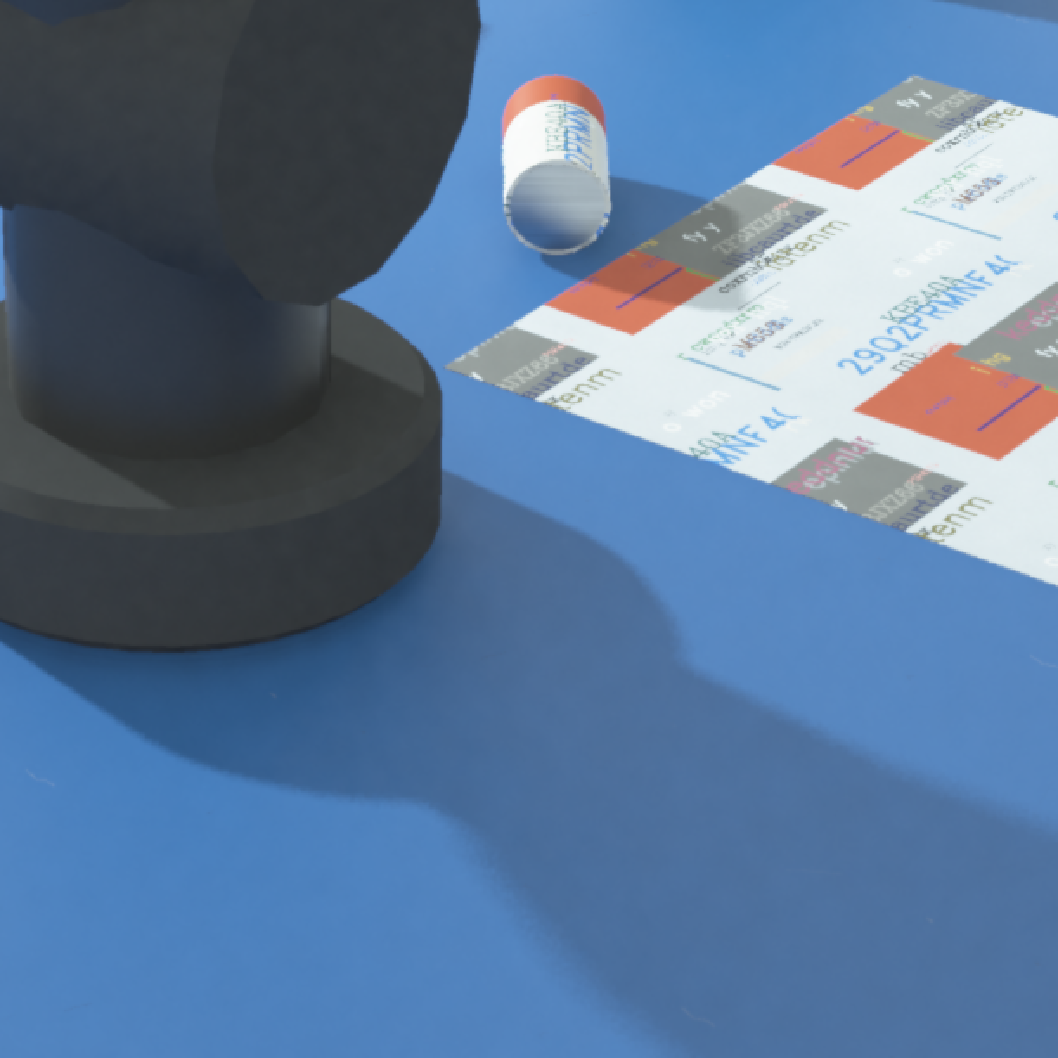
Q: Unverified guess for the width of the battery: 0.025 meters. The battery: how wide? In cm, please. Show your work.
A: Distance from the camera ≈ 117.6 cm
Edges: (505, 166), (607, 164)
Size in the image = sqrt((607 - 505)^2 + (166 - 164)^2) = 102 px
Focal length ≈ 4800 px
Physical size = distance from the camera * size in the image / focal length = 117.6 * 102 / 4800 = 2.5 cm
